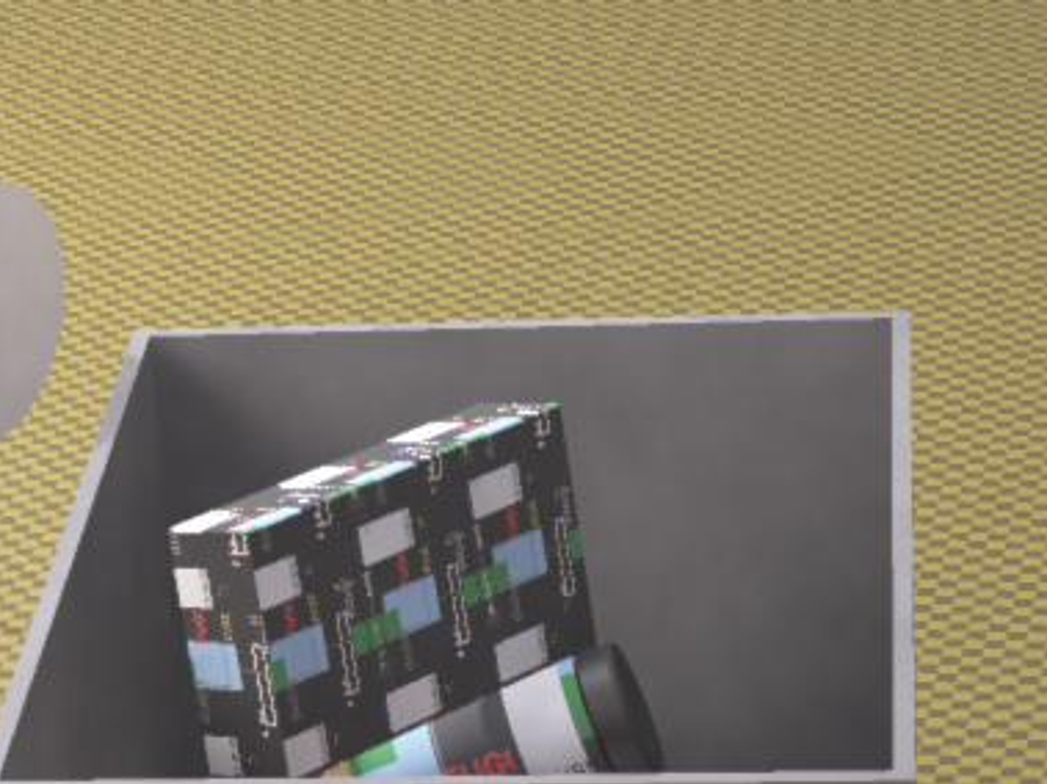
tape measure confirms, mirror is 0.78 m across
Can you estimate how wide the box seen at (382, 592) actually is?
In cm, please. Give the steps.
Depth ≈ 182.6 cm
Endpoints: (334, 464), (436, 718)
Apparent size = sqrt((436 - 334)^2 + (718 - 464)^2) = 274 px
Focal length ≈ 5160 px
True size = depth * apparent size / focal length = 182.6 * 274 / 5160 = 9.7 cm
